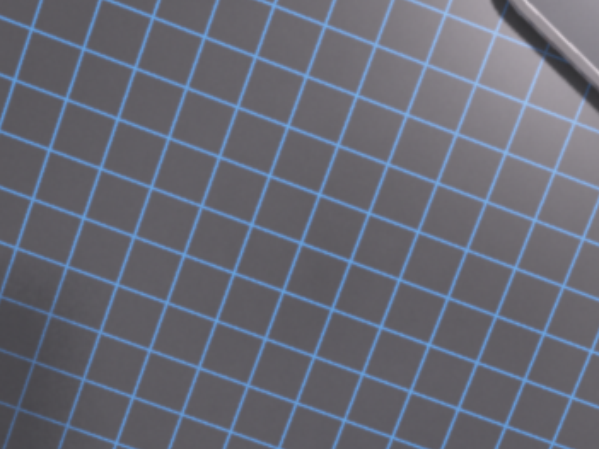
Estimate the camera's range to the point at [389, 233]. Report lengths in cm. 18.4 cm.
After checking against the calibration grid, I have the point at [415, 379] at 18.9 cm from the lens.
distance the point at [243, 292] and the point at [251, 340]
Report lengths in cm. 1.1 cm.
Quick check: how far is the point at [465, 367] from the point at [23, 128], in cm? 10.7 cm.
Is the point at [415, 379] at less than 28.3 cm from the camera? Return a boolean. True
